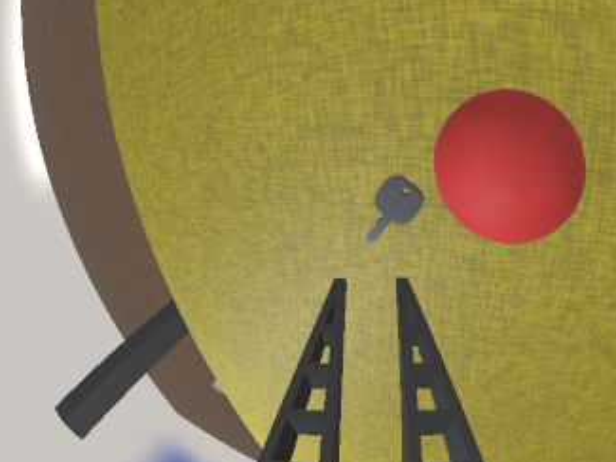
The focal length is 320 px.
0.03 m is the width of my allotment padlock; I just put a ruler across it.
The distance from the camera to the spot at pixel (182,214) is 0.26 m.
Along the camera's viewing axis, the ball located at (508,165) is 0.08 m out.
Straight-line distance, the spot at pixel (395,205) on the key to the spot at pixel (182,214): 0.18 m.
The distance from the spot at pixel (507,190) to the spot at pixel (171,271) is 0.32 m.
